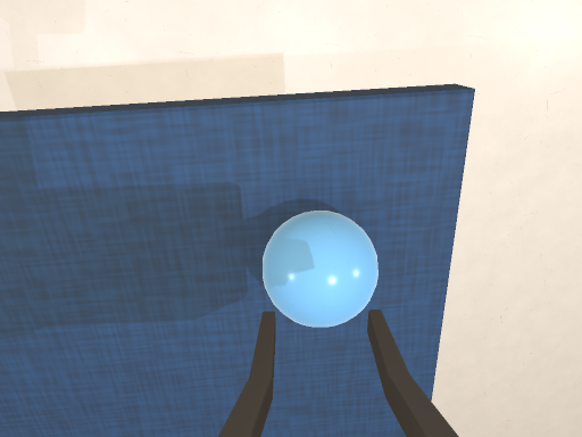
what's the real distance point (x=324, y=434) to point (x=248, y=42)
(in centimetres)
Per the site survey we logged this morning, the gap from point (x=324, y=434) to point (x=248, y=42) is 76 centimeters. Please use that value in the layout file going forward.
76 centimetres
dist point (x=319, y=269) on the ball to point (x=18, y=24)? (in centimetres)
About 92.4 centimetres
